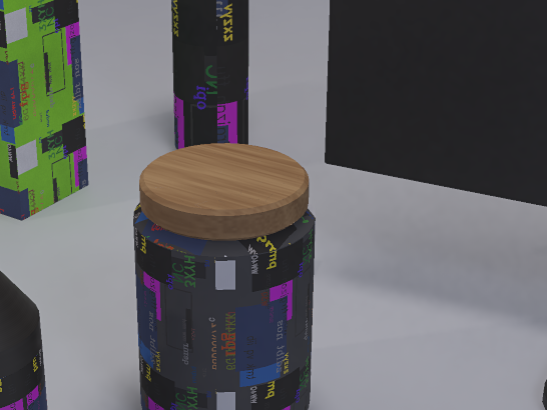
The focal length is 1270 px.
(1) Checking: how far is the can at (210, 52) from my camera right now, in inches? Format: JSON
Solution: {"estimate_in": 33.9}
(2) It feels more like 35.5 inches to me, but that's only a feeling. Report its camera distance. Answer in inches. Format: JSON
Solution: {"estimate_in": 33.9}
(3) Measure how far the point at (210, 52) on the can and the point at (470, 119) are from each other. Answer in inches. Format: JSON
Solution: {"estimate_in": 10.1}
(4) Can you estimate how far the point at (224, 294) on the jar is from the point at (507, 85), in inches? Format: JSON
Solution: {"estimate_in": 7.6}
